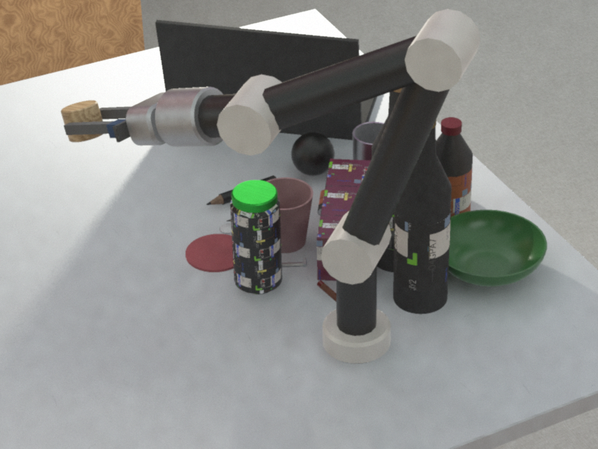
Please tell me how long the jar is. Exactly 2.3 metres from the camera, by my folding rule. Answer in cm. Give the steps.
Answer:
Depth: about 230.0 cm (from the question)
Edge pixels: (253, 180), (259, 294)
Size in pixels = sqrt((259 - 253)^2 + (294 - 180)^2) = 114 px
Focal length: about 1660 px
Real size = depth * size in pixels / focal length = 230.0 * 114 / 1660 = 15.8 cm
